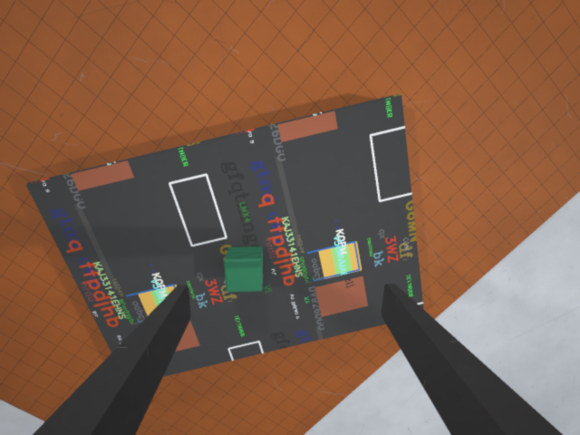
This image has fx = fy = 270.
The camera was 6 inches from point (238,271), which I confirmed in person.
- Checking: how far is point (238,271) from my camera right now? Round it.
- 6 inches.
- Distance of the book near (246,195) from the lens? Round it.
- 6 inches.
